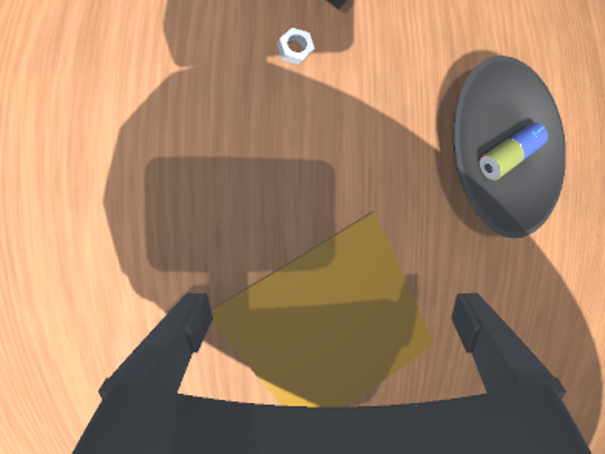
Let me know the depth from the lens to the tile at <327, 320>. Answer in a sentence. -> The distance between the lens and the tile at <327, 320> is 142 millimeters.
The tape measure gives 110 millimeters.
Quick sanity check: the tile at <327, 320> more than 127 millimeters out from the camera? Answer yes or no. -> No.
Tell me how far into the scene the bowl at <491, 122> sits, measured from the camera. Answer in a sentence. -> Relative to the camera, the bowl at <491, 122> sits at a depth of 115 millimeters.
